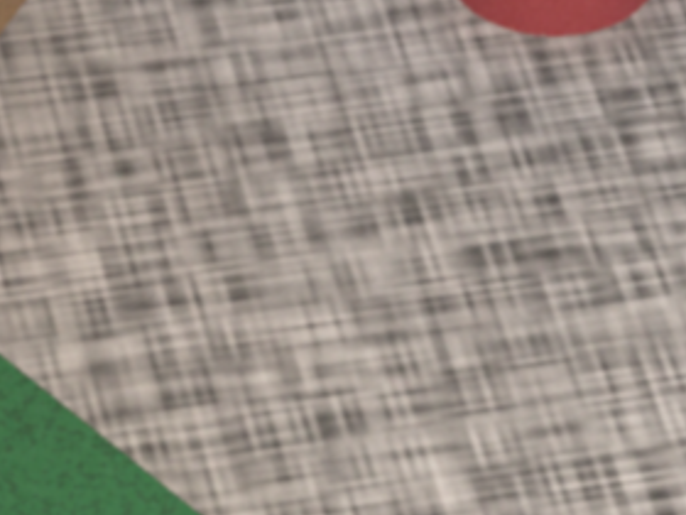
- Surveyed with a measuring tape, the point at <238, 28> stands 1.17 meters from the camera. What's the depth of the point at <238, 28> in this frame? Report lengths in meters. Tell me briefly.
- 1.17 meters.
